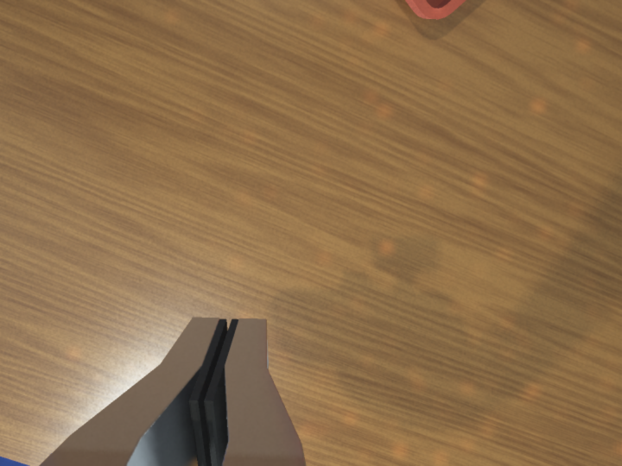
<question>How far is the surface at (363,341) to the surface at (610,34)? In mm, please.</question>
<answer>326 mm</answer>
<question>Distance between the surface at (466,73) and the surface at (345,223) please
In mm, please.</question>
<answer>153 mm</answer>
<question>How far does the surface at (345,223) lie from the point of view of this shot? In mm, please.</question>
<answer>401 mm</answer>
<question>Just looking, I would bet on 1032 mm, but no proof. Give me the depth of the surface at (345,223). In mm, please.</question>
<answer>401 mm</answer>
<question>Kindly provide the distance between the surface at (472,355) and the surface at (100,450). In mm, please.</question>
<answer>444 mm</answer>
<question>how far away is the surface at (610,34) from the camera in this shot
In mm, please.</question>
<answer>325 mm</answer>
